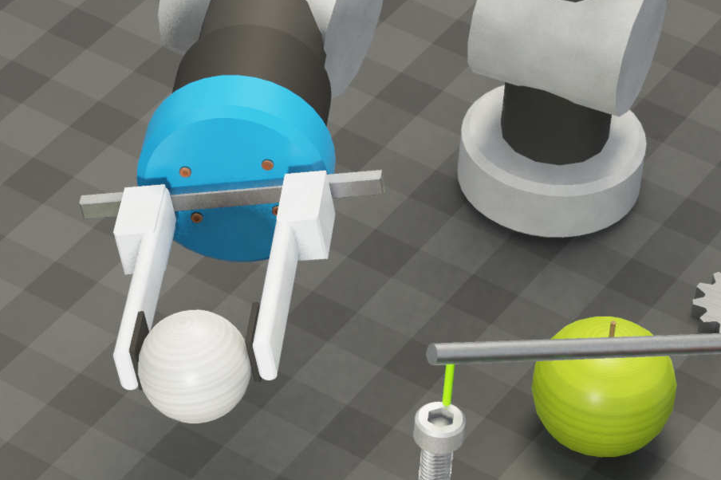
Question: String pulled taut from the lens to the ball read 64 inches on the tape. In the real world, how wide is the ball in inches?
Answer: 2.2 inches

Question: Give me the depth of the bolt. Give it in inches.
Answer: 62.8 inches

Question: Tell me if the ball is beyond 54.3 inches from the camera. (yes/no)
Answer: Yes

